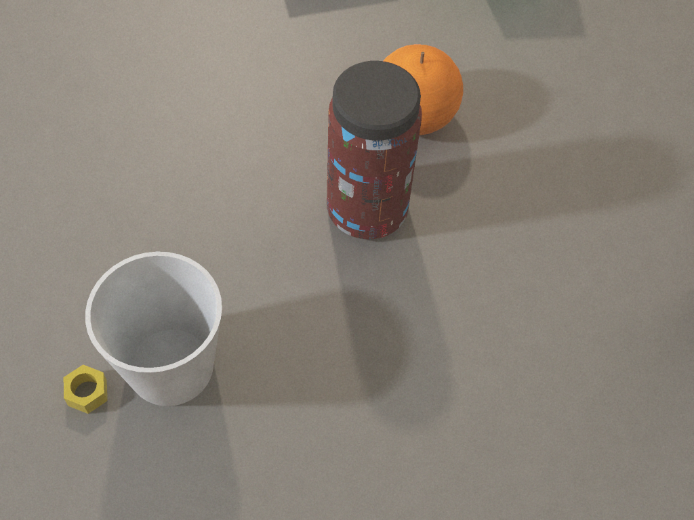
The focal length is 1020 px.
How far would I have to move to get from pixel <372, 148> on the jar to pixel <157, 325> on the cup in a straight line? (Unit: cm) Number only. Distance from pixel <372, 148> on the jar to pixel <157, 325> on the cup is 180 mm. 18
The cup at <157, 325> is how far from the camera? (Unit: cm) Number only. 65.5
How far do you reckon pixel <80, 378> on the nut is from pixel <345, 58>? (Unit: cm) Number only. 31.7
